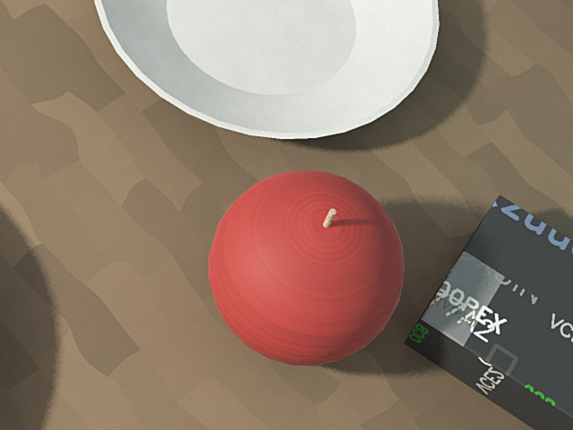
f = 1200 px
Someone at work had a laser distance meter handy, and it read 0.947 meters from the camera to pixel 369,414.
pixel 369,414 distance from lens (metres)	0.947
